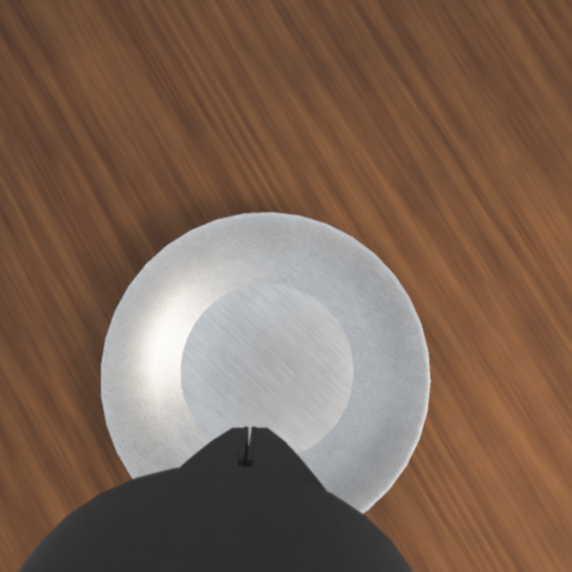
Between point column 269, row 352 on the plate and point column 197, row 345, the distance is 4.5 cm.
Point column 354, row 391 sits 26.6 cm from the camera.
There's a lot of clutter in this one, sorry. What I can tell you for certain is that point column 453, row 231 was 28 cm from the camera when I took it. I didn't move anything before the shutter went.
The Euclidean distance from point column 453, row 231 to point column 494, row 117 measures 8.1 cm.
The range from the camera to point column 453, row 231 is 28 cm.
